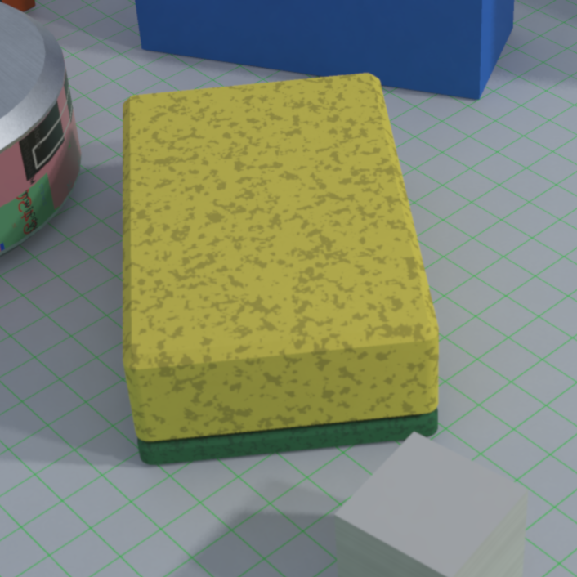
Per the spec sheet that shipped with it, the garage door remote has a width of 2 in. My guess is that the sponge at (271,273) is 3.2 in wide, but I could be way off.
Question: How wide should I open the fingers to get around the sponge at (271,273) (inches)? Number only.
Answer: 2.4

